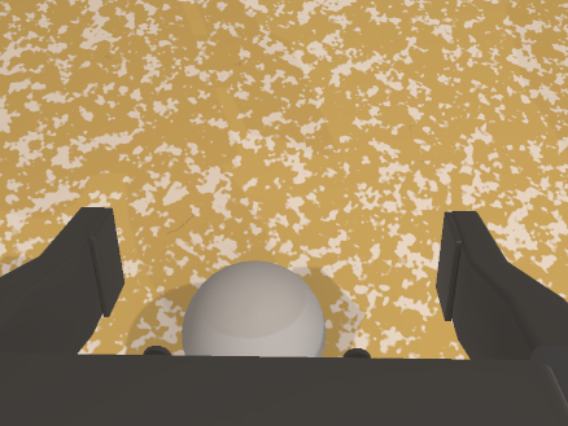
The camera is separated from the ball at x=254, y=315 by 161 mm.
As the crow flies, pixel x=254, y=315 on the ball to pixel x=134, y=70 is 122 mm.
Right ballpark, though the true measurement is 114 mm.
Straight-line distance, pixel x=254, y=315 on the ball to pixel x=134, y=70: 114 mm.
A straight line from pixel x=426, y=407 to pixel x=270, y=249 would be 115 mm long.
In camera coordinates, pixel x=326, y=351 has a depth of 185 mm.
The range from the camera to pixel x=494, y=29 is 240 mm.
